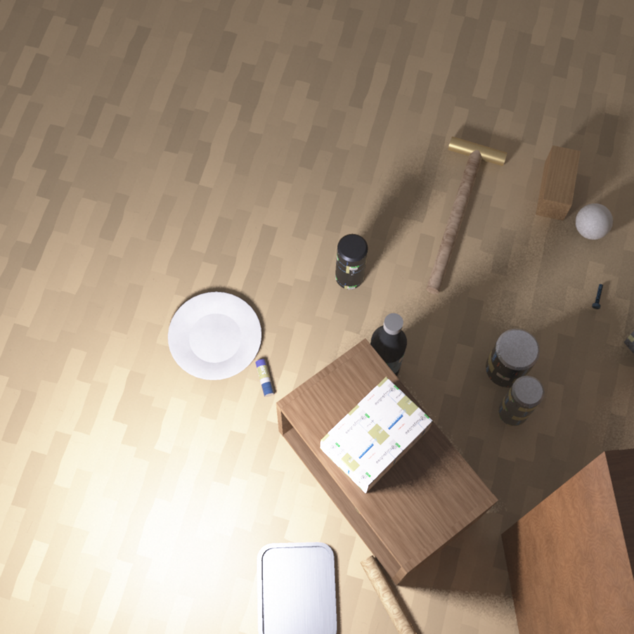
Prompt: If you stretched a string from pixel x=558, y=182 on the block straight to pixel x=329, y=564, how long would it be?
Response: Approximately 0.8 meters

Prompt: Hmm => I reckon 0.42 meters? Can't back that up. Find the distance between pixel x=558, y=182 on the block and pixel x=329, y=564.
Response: Approximately 0.8 meters

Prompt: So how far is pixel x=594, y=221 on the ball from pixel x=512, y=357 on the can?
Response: Approximately 0.33 meters

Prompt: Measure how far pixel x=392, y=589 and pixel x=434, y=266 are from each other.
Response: Approximately 0.58 meters

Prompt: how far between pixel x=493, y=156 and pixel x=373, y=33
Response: Approximately 0.37 meters

